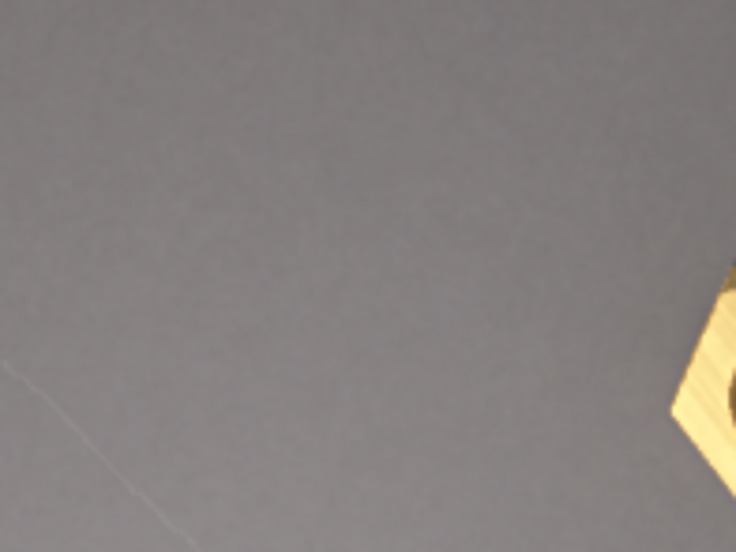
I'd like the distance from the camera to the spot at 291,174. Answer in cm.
14.9 cm
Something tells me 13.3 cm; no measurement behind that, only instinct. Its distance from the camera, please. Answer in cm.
14.9 cm
